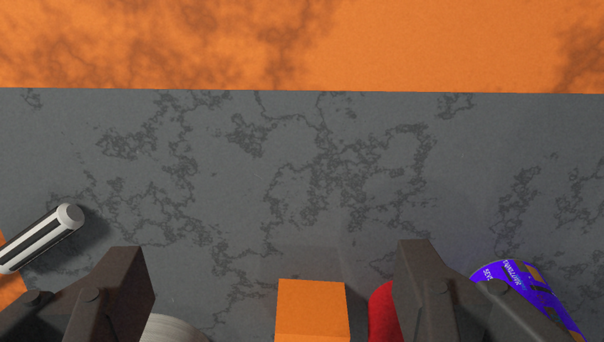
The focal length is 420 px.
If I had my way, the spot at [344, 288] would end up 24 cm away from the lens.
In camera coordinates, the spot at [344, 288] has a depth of 29.1 cm.
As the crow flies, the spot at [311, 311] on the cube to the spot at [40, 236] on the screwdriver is 17.3 cm.
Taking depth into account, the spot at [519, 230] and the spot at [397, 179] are 9.2 cm apart.
